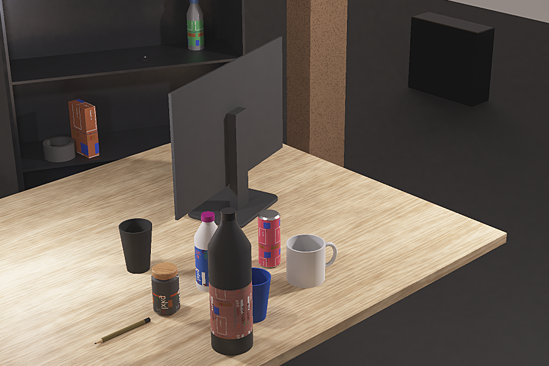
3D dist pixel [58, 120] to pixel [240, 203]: 3.1 ft.
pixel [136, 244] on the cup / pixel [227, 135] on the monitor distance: 1.4 ft.
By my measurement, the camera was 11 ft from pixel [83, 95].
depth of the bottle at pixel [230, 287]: 6.7 ft.
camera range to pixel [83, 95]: 11 ft.
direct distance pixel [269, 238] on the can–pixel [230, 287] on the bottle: 1.2 ft.
